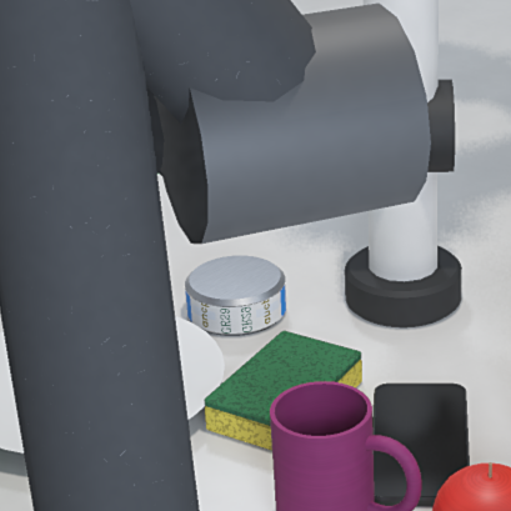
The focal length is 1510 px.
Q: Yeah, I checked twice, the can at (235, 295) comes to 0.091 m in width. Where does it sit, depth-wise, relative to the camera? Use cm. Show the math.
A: Real span ≈ 9.1 cm (as stated)
Endpoints: (186, 298), (285, 293)
Apparent span = √((285 − 186)² + (298 − 293)²) = 99 px
Depth = focal length × real span / apparent span = 1510 × 9.1 / 99 = 138.8 cm
